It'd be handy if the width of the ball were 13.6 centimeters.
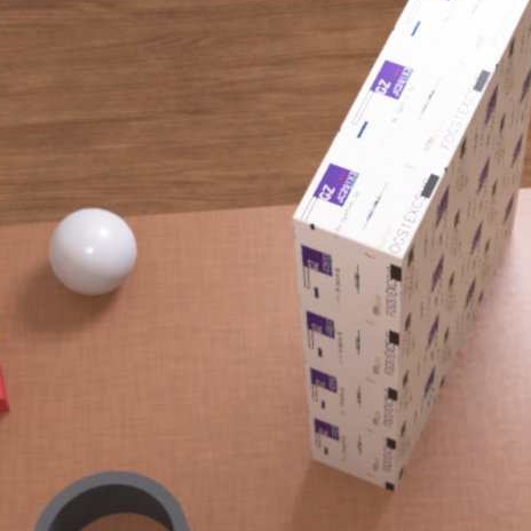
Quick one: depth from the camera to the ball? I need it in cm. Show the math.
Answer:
Real size ~ 5.5 cm
Edges: (62, 282), (123, 221)
Apparent size = sqrt((123 - 62)**2 + (282 - 221)**2) = 86 px
Focal length ~ 1600 px
Depth = focal length * real size / apparent size = 1600 * 5.5 / 86 = 102.3 cm
